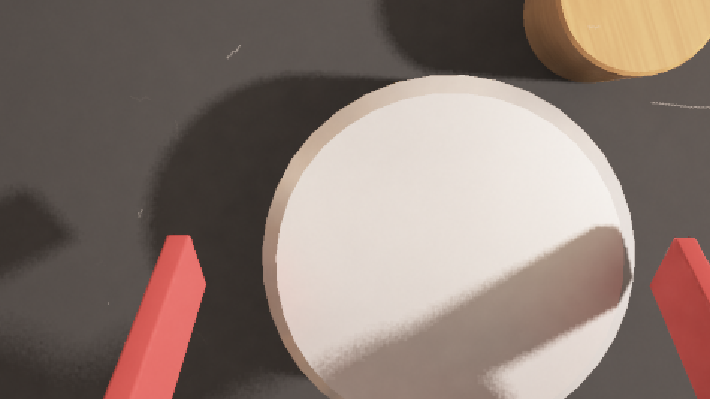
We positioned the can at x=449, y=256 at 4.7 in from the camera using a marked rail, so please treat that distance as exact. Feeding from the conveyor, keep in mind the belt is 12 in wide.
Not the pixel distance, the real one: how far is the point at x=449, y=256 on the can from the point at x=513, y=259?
Approximately 0.5 in.
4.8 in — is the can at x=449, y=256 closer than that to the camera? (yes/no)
Yes.
